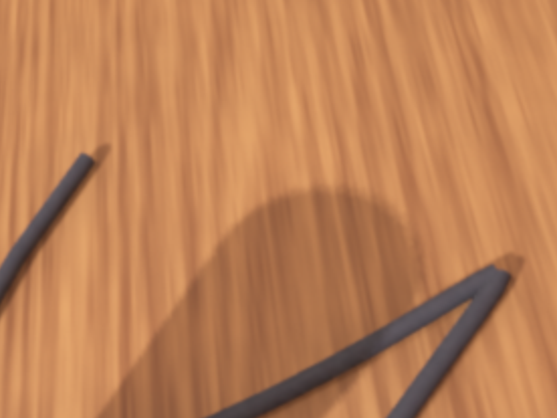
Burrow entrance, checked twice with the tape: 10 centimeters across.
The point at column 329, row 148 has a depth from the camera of 39 centimeters.
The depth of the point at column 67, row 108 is 43 centimeters.
